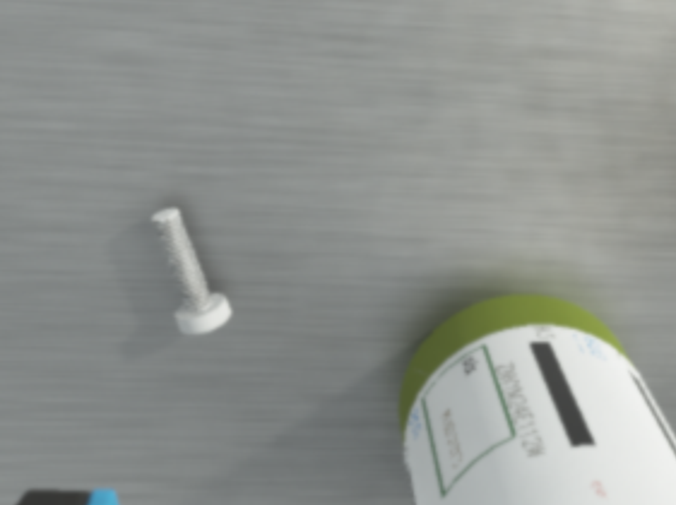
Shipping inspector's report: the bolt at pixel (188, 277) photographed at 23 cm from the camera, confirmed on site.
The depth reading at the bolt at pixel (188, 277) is 23 cm.
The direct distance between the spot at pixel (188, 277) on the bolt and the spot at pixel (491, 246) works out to 5.6 cm.
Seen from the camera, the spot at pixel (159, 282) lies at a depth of 23.7 cm.
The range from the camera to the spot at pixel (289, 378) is 24.6 cm.
